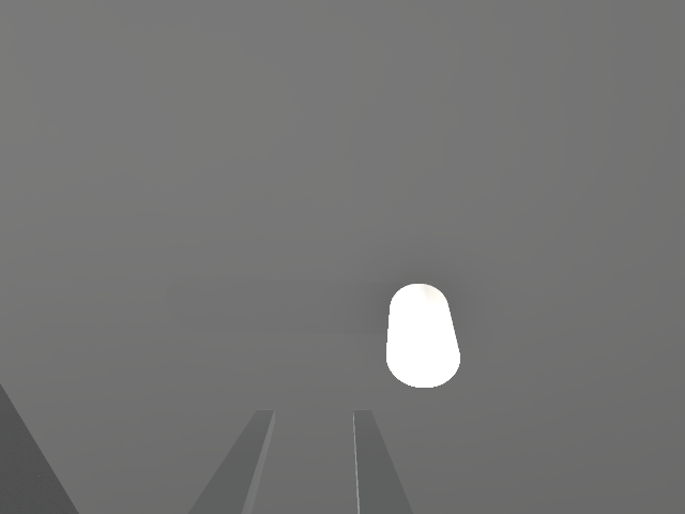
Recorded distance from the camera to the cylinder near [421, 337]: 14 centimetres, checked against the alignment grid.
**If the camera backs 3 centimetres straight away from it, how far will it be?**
17 centimetres

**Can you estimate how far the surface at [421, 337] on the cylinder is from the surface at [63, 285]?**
approx. 19.4 centimetres

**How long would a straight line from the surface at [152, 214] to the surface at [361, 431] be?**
approx. 14.6 centimetres

